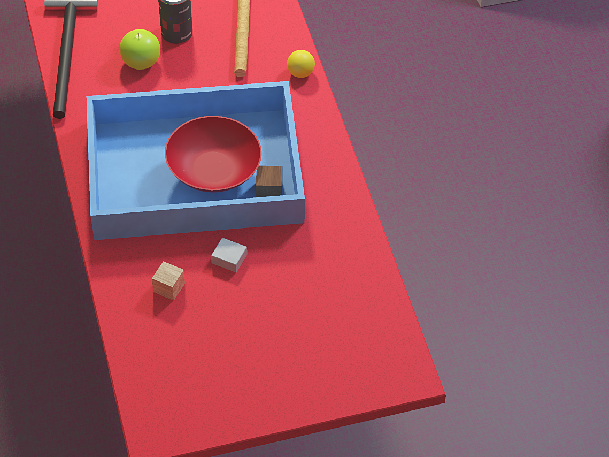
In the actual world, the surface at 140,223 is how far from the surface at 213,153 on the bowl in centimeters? 22 cm
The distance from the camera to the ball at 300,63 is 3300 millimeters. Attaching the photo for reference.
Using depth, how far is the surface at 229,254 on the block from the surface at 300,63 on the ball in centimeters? 49 cm
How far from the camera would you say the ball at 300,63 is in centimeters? 330 cm
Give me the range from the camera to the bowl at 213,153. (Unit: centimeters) 318 cm
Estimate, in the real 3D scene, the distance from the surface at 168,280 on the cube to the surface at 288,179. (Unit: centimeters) 35 cm
